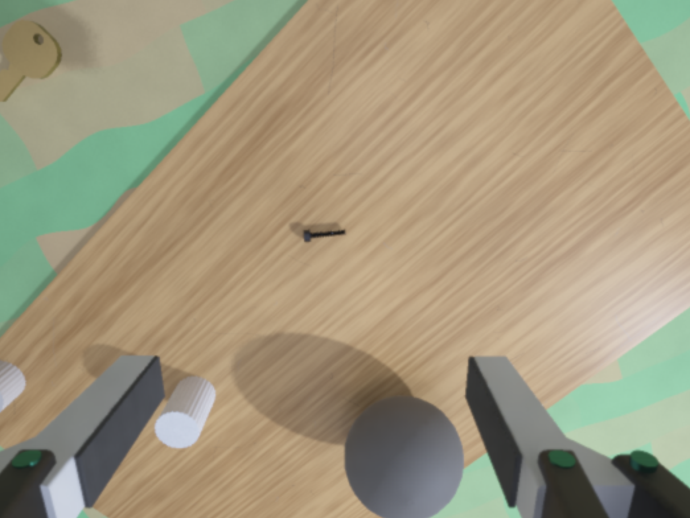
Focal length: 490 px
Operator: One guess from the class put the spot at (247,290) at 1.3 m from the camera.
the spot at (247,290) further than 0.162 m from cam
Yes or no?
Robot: Yes
